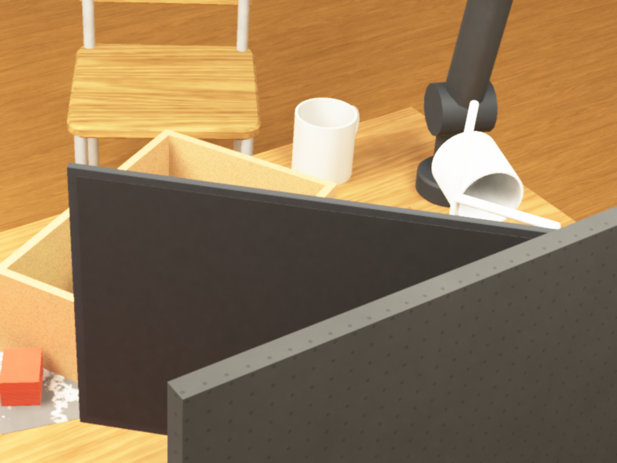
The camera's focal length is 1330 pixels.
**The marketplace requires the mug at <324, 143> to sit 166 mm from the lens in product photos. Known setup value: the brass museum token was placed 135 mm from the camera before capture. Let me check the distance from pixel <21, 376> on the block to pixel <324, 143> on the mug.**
600 mm

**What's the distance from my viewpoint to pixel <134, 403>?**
1369 mm

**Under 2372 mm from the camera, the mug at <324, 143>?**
Yes

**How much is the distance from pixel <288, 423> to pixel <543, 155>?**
3077 mm

